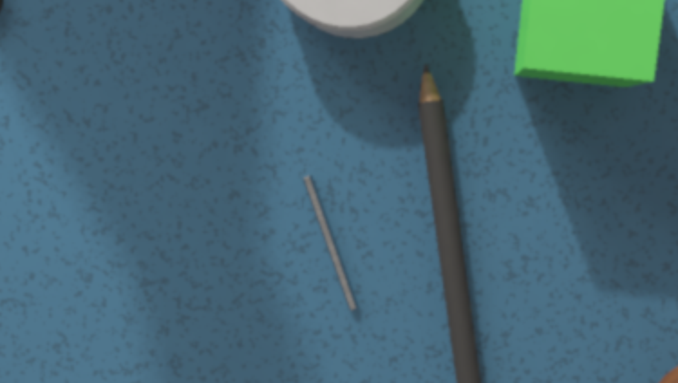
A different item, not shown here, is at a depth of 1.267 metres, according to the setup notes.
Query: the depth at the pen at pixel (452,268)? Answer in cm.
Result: approximately 27.2 cm
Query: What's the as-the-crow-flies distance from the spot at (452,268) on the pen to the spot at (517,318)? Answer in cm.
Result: approximately 2.9 cm
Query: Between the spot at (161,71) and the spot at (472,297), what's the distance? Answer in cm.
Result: approximately 12 cm
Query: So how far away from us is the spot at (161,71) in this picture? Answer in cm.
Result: approximately 28.8 cm
